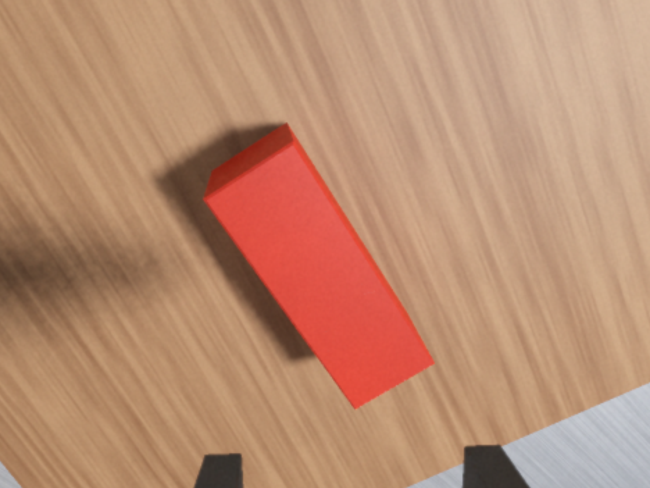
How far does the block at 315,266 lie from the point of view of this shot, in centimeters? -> 19.8 cm.
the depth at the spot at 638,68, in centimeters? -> It's roughly 23.3 cm from the lens.
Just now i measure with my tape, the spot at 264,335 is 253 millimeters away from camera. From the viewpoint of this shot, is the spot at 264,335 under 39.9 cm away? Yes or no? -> Yes.
